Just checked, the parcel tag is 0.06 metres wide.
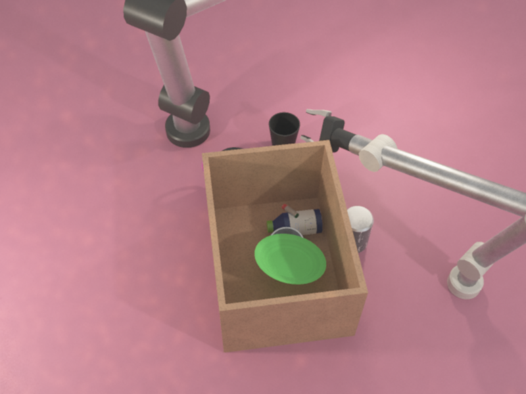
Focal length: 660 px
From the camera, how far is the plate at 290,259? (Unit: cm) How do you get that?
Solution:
Actual size ≈ 16.8 cm
Edge pixels: (255, 250), (325, 267)
Size in pixels = √((325 - 255)² + (267 - 250)²) = 72 px
Distance = focal length × actual size / size in pixels = 660 × 16.8 / 72 = 154.0 cm
